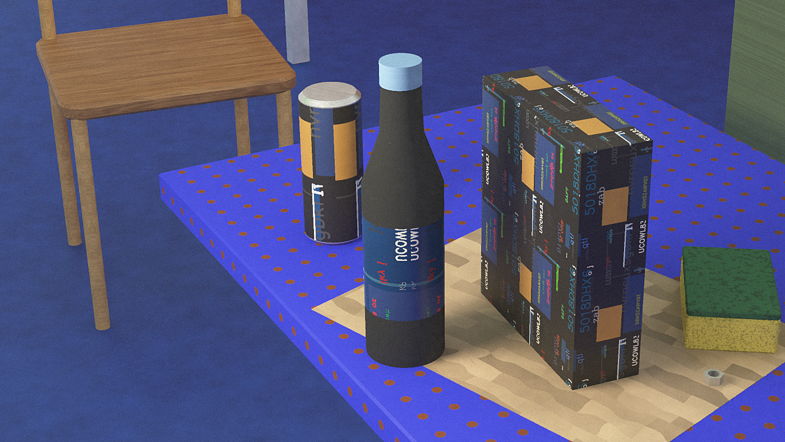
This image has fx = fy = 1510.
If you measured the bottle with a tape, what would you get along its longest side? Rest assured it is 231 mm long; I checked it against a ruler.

It's 231 mm, as stated.

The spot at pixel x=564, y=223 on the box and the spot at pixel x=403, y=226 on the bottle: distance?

It comes to 112 mm.

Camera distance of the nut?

Depth: 1065 mm.

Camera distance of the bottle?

It's 1047 mm away.

